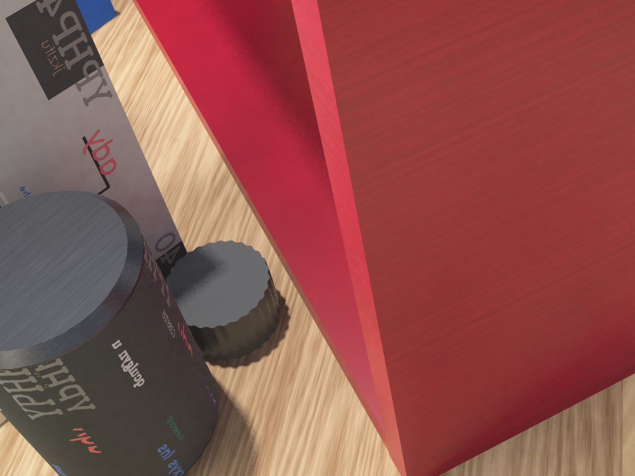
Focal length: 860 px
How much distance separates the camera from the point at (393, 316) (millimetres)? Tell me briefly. Looks like 242 millimetres.
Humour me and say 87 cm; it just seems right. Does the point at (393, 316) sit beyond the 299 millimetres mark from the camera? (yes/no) no
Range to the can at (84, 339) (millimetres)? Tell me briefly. Maybe 265 millimetres.
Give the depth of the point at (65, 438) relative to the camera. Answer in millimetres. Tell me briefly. Roughly 299 millimetres from the viewpoint.
